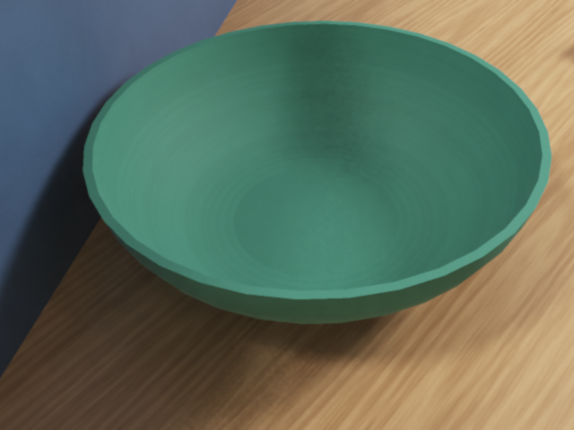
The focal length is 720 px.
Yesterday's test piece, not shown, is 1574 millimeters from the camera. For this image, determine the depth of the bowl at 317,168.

301 millimeters

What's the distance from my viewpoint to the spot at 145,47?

311 millimeters

